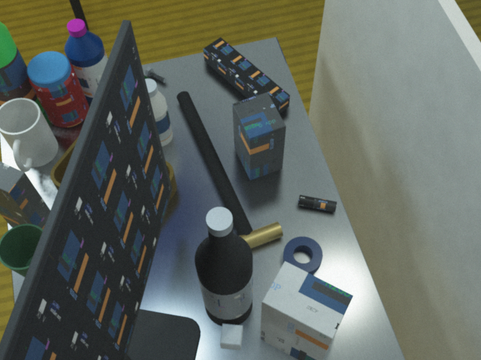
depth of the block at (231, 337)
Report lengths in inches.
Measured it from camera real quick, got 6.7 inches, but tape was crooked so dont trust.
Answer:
33.6 inches.
